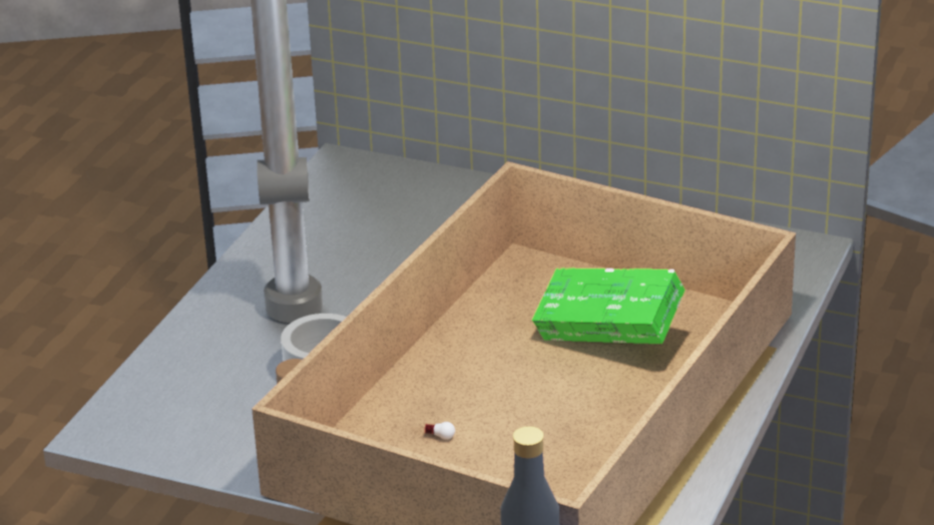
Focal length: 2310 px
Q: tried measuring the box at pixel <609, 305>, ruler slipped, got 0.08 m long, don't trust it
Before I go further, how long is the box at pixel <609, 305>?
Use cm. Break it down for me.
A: Distance ≈ 280.7 cm
Edge pixels: (539, 303), (678, 307)
Apparent span = sqrt((678 - 539)^2 + (307 - 303)^2) = 139 px
Actual span = distance * apparent span / focal length = 280.7 * 139 / 2310 = 16.9 cm
